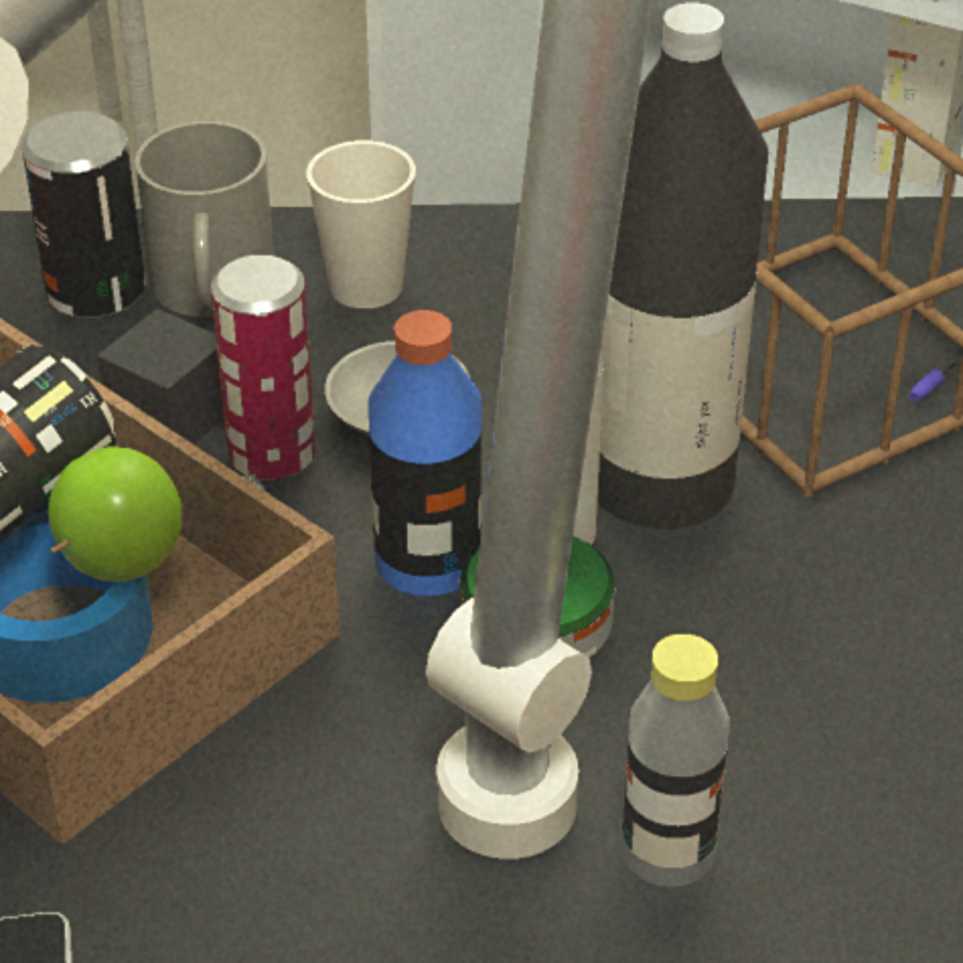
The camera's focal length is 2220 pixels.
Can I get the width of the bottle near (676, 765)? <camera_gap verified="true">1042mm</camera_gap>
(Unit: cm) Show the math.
Distance ≈ 104.2 cm (as stated)
Edges: (626, 755), (725, 765)
Apparent size = √((725 - 626)² + (765 - 755)²) = 100 px
True size = distance · apparent size / focal length = 104.2 · 100 / 2220 = 4.7 cm
